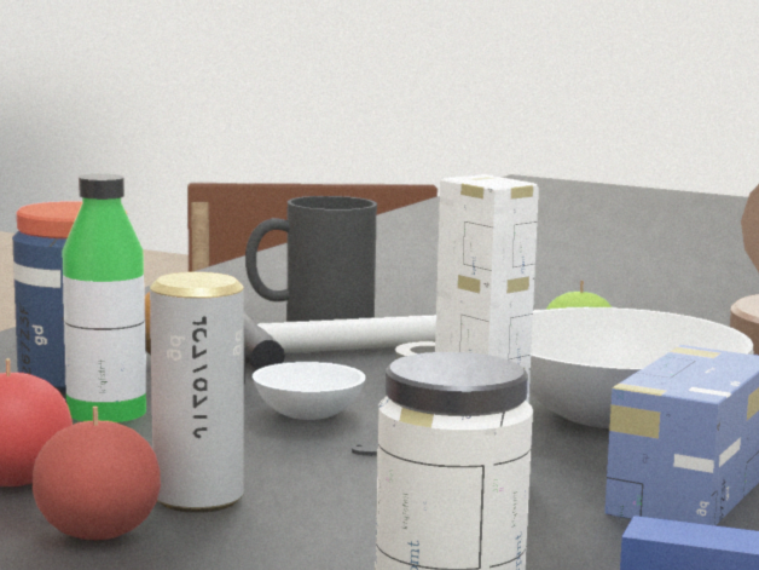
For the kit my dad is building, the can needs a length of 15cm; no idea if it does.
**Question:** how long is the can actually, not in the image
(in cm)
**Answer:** 13.9 cm

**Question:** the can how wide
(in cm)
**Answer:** 5.2 cm

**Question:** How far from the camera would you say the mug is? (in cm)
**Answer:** 140 cm

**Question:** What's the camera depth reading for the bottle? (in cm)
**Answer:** 111.6 cm

